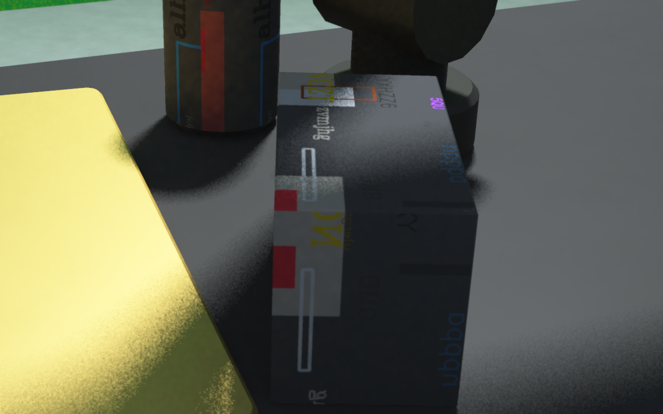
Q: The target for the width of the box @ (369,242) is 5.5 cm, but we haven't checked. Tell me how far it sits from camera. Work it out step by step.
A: True size ≈ 7.0 cm
Opposite edges: (273, 237), (475, 242)
Size in pixels = √((475 - 273)² + (242 - 237)²) = 202 px
Focal length ≈ 1170 px
Depth = focal length × true size / size in pixels = 1170 × 7.0 / 202 = 40.5 cm
